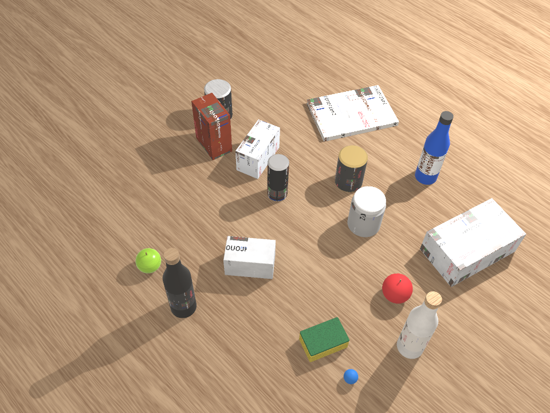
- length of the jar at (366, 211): 0.13 metres
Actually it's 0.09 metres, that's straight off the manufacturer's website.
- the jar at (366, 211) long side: 0.09 metres
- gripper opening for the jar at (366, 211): 0.06 metres
